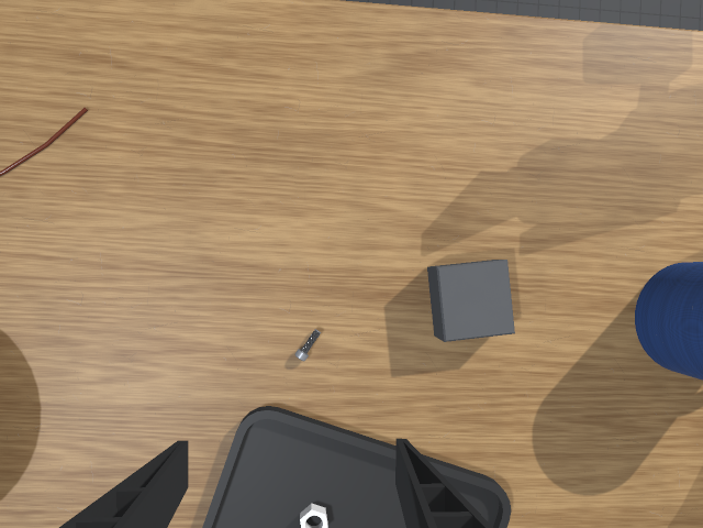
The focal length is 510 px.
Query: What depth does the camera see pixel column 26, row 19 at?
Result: 36.9 cm.
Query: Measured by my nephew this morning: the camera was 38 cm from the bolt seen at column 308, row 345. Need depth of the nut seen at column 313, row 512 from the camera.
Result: 37.4 cm.
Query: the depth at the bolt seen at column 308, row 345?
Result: 38 cm.
